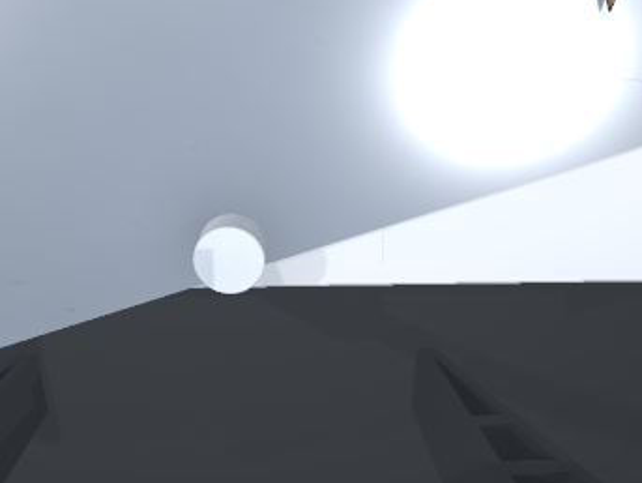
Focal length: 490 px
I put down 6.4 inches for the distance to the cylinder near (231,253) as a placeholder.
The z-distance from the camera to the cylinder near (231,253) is 8.2 inches.
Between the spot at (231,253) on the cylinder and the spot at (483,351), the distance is 39.1 inches.
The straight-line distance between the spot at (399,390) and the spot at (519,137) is 37.9 inches.
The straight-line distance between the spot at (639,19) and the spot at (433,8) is 3.4 inches.
